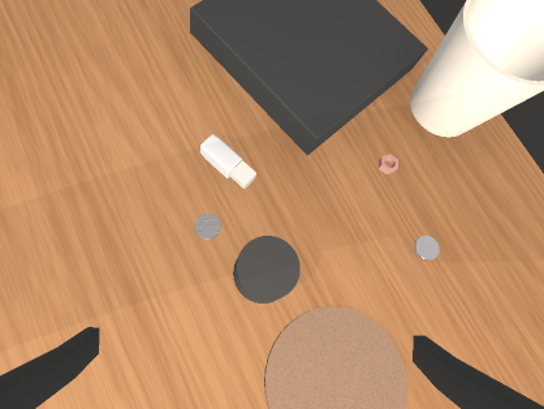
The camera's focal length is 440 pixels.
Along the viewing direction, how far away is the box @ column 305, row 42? ~32.7 cm.
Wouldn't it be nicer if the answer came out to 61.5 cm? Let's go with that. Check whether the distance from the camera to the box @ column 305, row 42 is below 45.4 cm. Yes.
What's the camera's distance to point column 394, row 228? ~32.7 cm.
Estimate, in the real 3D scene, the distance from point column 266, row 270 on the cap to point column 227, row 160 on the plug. ~8.2 cm.
